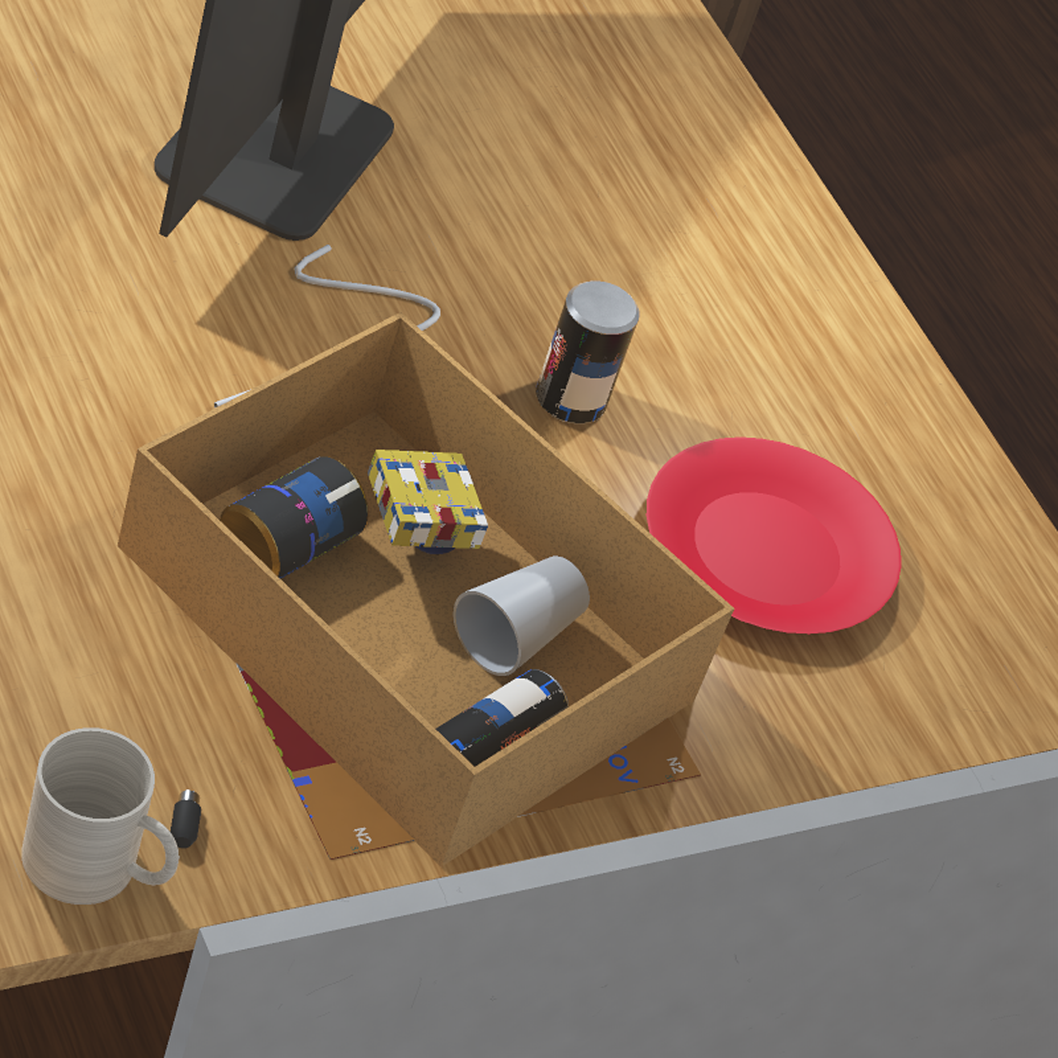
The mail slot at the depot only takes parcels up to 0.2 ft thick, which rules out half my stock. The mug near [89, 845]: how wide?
about 0.3 ft
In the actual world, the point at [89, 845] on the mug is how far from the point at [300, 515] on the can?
about 1.3 ft
